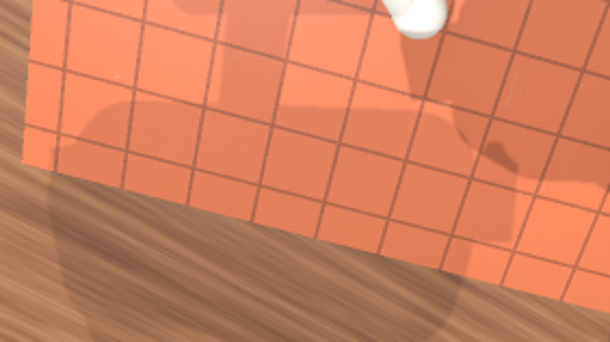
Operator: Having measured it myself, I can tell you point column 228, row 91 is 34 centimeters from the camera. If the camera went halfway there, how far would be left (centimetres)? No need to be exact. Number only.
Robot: 17
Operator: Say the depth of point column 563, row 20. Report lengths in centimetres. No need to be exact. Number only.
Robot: 31
